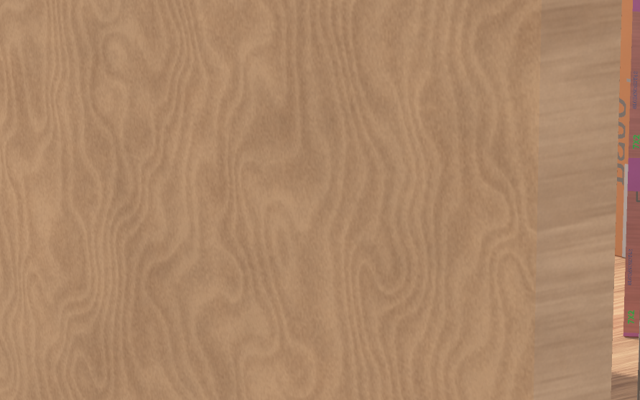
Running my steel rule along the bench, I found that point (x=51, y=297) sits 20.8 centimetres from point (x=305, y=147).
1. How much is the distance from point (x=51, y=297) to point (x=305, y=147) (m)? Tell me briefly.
Measured in 3D, the distance from point (x=51, y=297) to point (x=305, y=147) is 0.208 m.
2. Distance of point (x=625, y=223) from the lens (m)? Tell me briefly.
The range from the camera to point (x=625, y=223) is 2.113 m.
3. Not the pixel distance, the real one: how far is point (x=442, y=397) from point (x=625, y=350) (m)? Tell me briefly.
The straight-line distance between point (x=442, y=397) and point (x=625, y=350) is 1.017 m.
